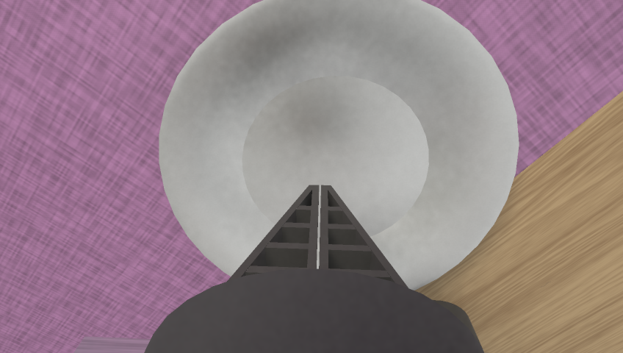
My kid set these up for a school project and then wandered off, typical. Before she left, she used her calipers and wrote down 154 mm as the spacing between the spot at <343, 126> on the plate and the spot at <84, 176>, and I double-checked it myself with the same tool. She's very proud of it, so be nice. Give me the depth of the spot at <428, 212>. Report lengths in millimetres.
209 mm

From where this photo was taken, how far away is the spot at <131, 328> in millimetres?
274 mm

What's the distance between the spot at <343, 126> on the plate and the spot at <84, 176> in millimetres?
154 mm

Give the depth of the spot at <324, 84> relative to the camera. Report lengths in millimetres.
180 mm

